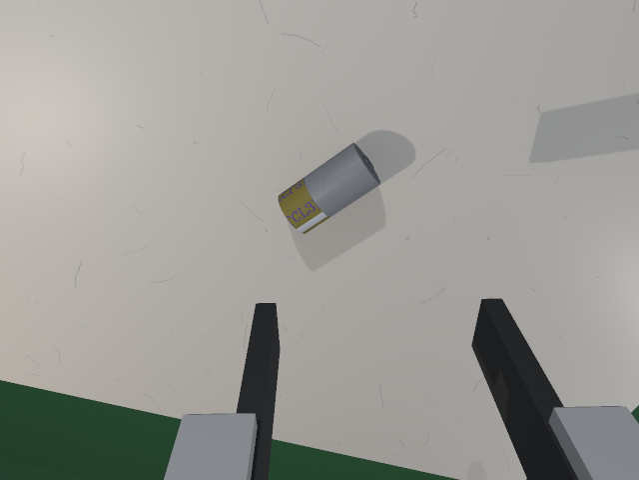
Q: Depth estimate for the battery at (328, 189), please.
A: 0.226 metres
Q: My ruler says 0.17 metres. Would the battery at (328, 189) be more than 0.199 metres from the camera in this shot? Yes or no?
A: No
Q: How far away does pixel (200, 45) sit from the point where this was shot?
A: 0.162 metres
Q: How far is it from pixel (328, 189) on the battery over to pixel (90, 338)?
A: 0.155 metres
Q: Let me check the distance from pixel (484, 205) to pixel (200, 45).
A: 0.133 metres
